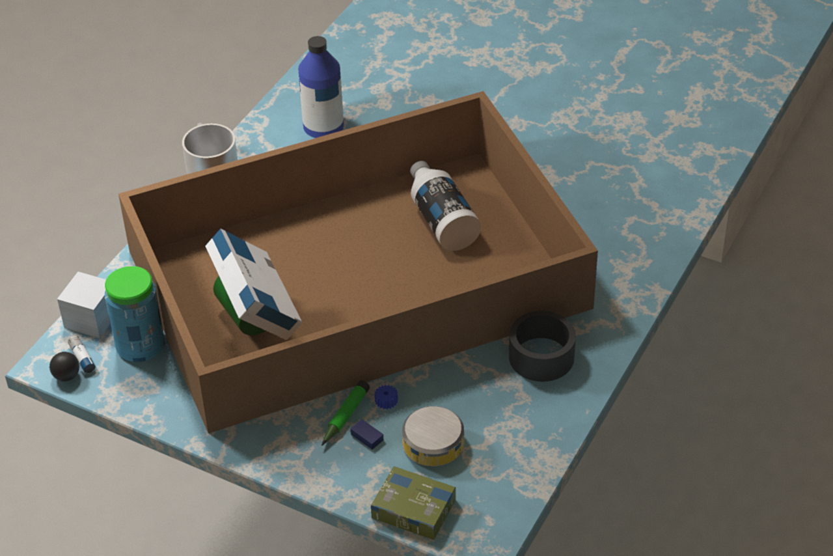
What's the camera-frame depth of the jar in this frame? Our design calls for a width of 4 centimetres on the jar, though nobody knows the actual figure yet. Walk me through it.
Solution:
Physical size ~ 7.0 cm
Edge pixels: (109, 318), (158, 309)
Size in the image = sqrt((158 - 109)**2 + (318 - 309)**2) = 50 px
Focal length ~ 1720 px
Distance from the camera = focal length * physical size / size in the image = 1720 * 7.0 / 50 = 240.8 cm
